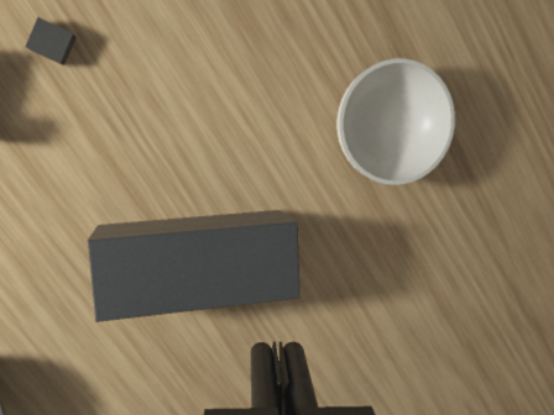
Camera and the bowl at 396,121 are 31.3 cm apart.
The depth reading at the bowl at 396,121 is 31.3 cm.
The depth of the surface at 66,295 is 28.1 cm.
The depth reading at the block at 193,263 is 25.3 cm.
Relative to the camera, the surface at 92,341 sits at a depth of 29 cm.
